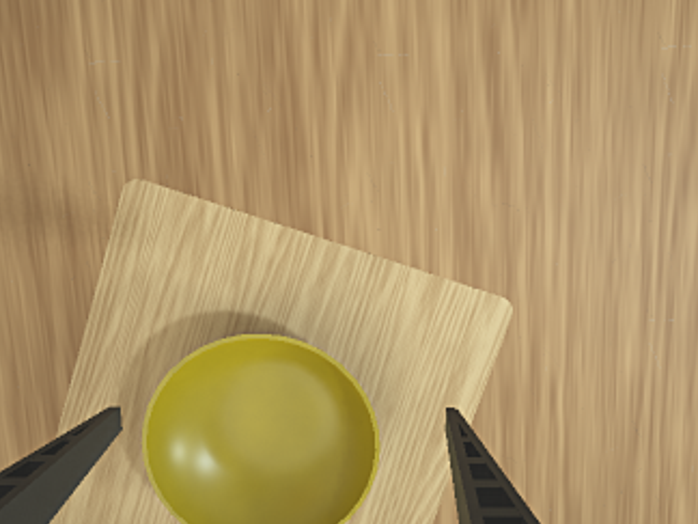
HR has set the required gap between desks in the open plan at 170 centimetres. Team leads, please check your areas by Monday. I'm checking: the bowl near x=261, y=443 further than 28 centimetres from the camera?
yes
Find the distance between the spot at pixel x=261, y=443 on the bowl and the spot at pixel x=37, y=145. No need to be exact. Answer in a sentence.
It's about 25 centimetres.
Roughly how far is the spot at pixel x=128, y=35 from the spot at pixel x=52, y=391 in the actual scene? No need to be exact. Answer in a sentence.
It's about 25 centimetres.
